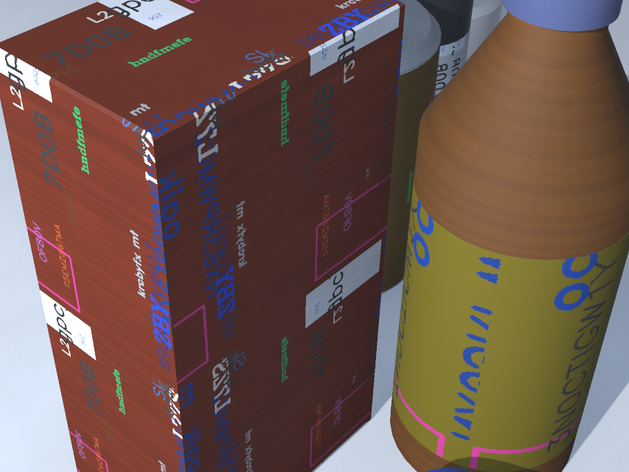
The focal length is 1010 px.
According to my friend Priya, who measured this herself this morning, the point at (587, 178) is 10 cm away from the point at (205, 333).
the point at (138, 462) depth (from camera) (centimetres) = 28.3
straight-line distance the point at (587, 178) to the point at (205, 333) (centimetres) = 10
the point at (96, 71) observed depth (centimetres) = 21.7
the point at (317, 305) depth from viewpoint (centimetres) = 27.9
